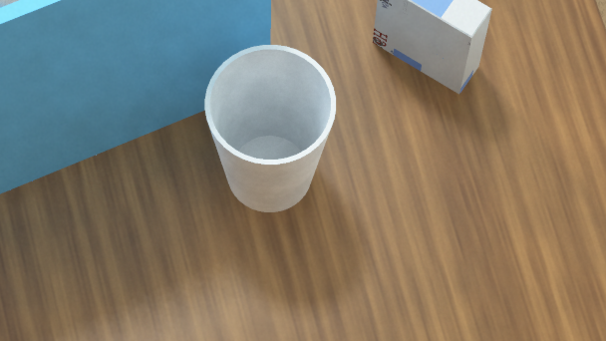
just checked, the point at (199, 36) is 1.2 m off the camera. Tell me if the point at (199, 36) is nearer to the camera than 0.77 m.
No.
